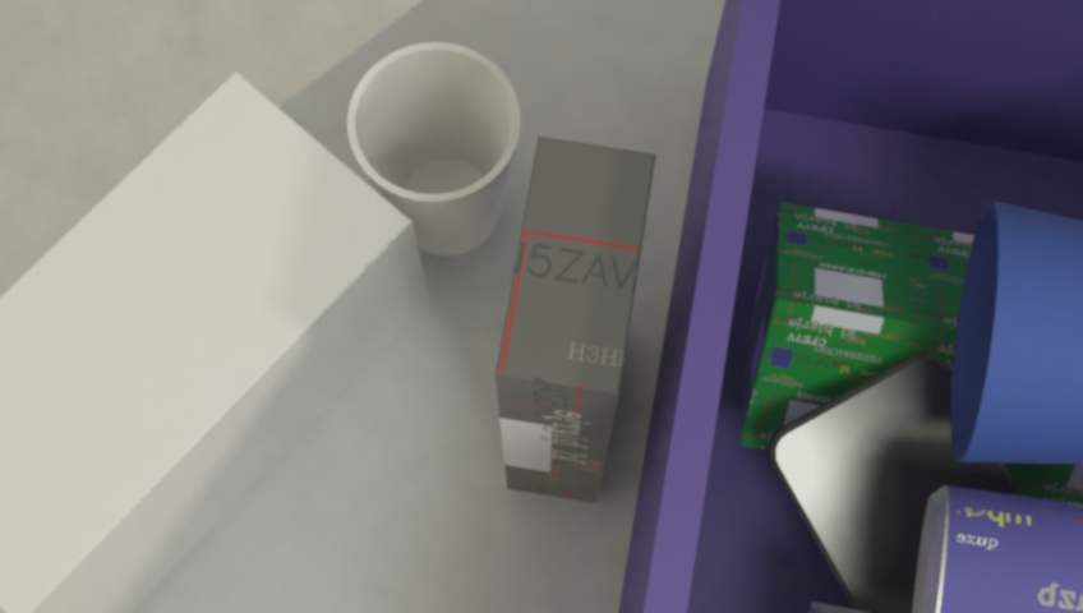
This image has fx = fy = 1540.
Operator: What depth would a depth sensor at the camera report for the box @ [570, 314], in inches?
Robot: 18.8
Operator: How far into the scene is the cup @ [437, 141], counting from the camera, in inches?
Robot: 26.7
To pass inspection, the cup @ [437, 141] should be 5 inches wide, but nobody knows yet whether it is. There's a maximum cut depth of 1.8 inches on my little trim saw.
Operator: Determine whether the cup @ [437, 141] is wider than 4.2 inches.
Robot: Nope.
